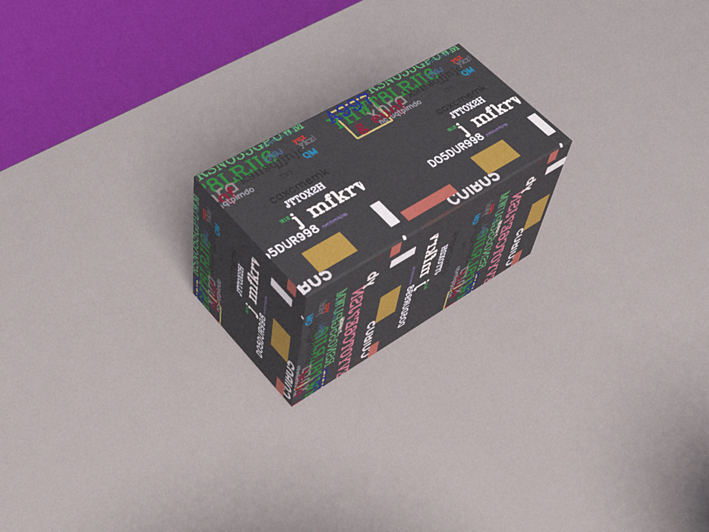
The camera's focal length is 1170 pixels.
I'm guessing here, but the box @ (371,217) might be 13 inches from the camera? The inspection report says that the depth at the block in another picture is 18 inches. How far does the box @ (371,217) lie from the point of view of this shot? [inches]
16 inches
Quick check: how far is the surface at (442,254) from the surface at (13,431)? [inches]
7 inches
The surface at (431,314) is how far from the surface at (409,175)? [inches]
3 inches
